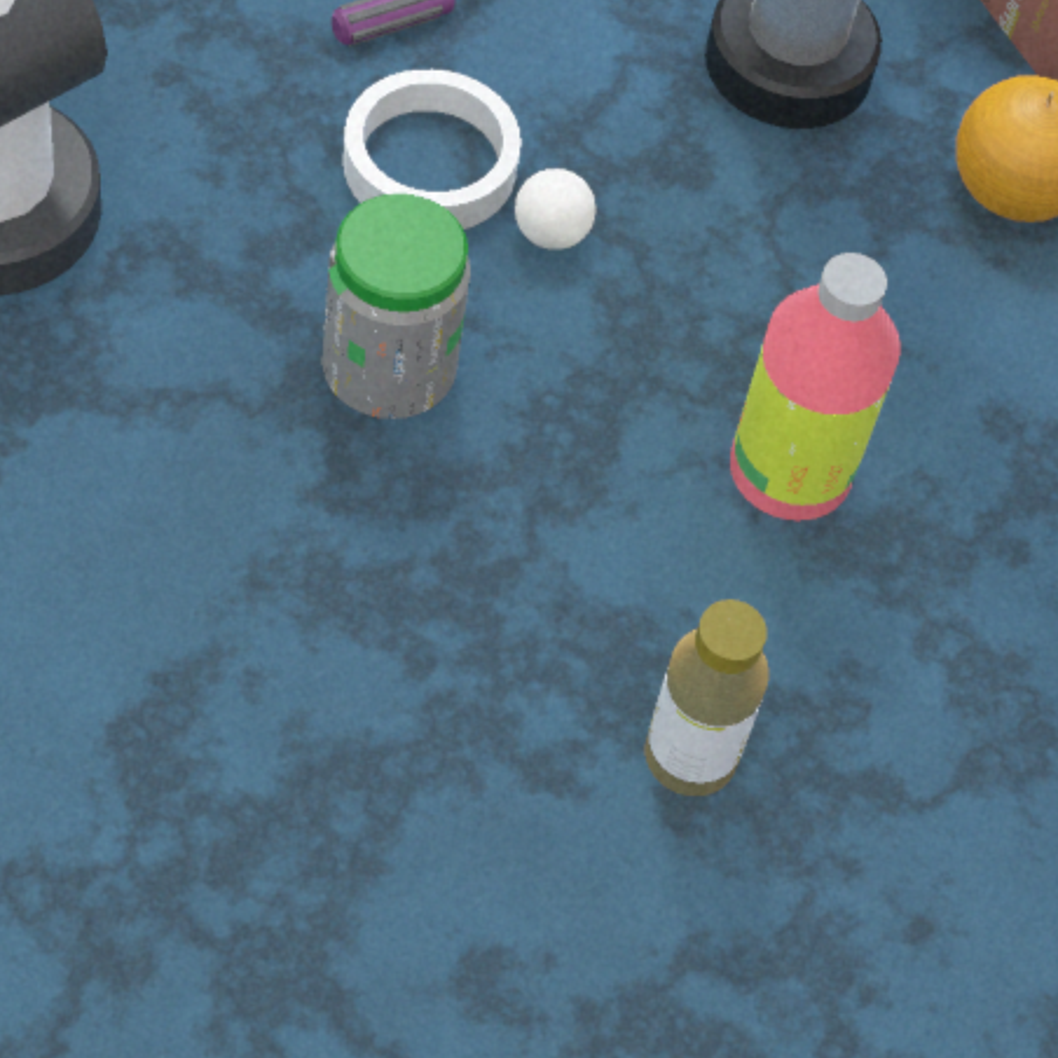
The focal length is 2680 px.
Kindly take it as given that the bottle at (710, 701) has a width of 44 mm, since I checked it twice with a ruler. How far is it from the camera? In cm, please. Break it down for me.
True size ≈ 4.4 cm (from the question)
Edges: (663, 681), (756, 713)
Size in the image = √((756 - 663)² + (713 - 681)²) = 98 px
Distance = focal length · true size / size in the image = 2680 · 4.4 / 98 = 120.3 cm
